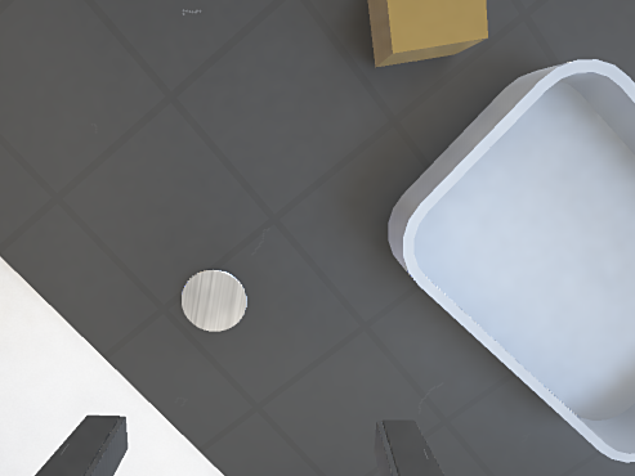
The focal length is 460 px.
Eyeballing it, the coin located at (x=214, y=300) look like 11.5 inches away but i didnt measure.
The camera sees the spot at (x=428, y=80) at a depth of 6.2 inches.
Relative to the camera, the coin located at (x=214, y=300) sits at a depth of 6.6 inches.
